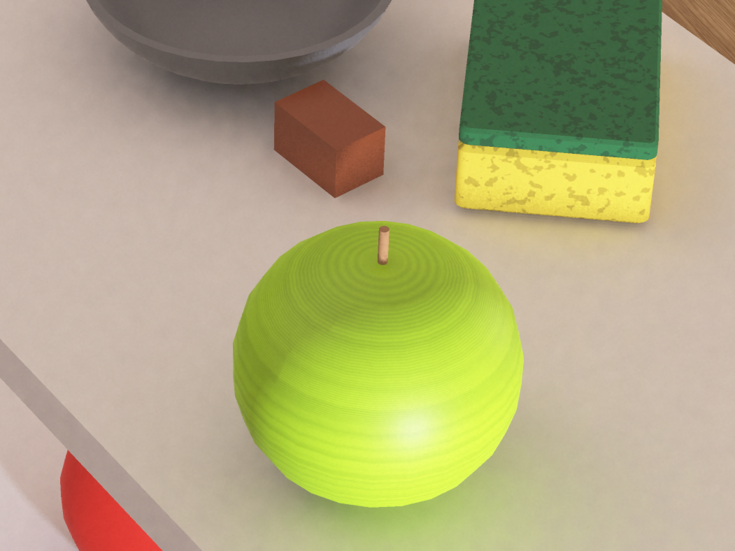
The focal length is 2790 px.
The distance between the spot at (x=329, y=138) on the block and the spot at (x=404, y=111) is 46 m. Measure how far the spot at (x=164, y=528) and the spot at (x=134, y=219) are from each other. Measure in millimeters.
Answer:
I get 116 millimeters.
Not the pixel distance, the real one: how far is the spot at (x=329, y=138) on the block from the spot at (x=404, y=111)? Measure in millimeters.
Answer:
I think there's been a mix-up: it looks like 46 millimeters, not 46 m.
